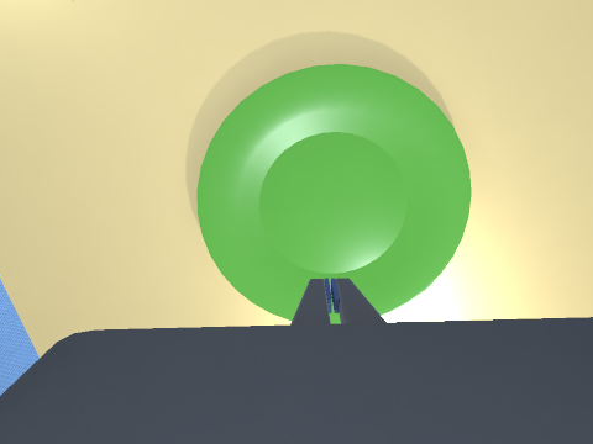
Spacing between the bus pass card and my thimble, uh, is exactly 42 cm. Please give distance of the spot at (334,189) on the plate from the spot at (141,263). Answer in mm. 220
